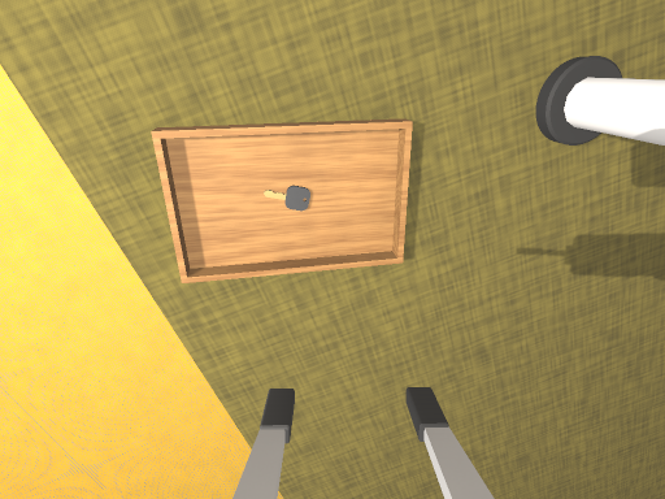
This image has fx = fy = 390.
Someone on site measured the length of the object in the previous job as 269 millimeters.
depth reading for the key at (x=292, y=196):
422 millimeters
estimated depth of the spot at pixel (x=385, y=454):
631 millimeters
